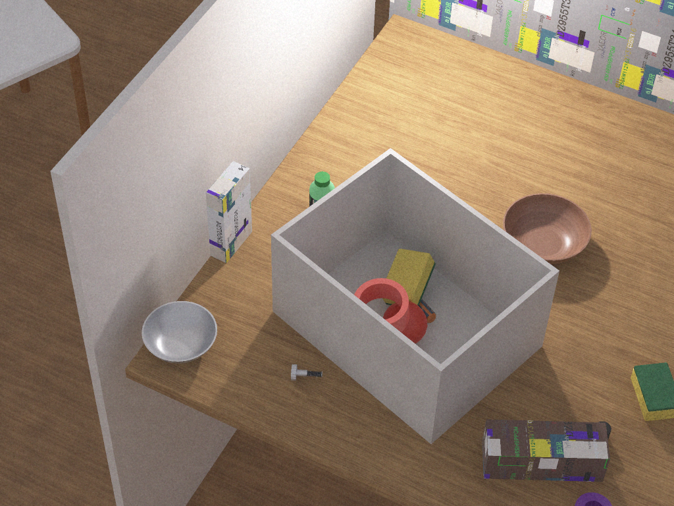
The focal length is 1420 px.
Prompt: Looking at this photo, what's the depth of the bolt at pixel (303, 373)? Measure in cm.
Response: 251

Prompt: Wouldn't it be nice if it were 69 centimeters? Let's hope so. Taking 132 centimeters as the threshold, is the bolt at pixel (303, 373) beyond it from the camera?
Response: yes

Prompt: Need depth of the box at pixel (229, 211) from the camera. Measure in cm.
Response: 261

